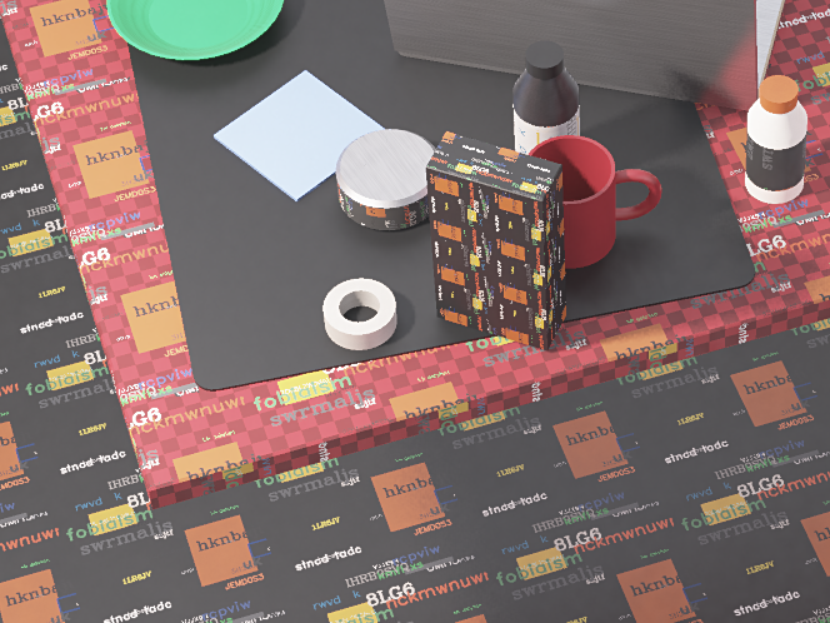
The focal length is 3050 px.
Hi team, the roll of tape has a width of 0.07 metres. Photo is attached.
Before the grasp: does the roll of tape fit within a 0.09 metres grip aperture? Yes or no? yes
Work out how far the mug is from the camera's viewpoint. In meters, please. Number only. 2.99
